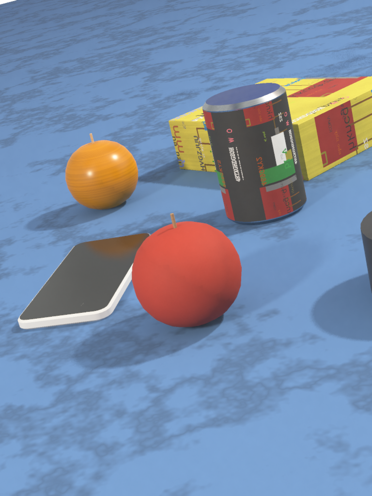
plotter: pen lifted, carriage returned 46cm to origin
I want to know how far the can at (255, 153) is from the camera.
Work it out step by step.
Real size ≈ 12.4 cm
Edge pixels: (241, 87), (268, 222)
Size in the image = √((268 - 241)² + (222 - 87)²) = 138 px
Focal length ≈ 910 px
Distance from the camera = focal length · real size / size in the image = 910 · 12.4 / 138 = 81.8 cm
